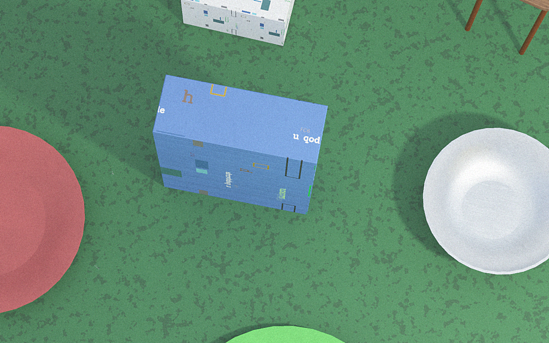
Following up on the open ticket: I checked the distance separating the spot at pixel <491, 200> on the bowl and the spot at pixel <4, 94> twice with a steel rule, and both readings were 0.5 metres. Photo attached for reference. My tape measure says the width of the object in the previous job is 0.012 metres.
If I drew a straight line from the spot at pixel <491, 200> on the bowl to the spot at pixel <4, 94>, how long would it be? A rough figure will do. 0.5 metres
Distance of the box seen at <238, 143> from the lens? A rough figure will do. 1.2 metres
